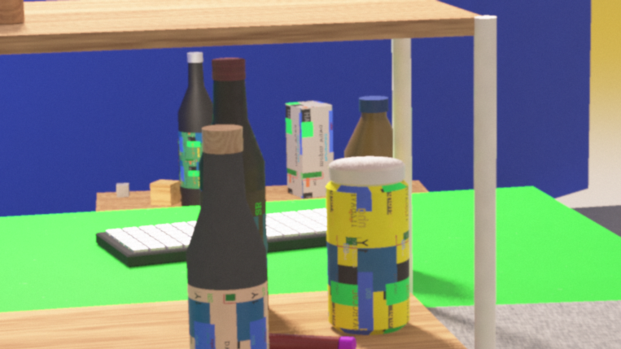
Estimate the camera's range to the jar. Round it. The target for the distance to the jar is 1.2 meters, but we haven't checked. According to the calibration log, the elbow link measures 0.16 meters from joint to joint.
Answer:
Approximately 1.6 meters.
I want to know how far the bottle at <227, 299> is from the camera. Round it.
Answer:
Approximately 1.4 meters.
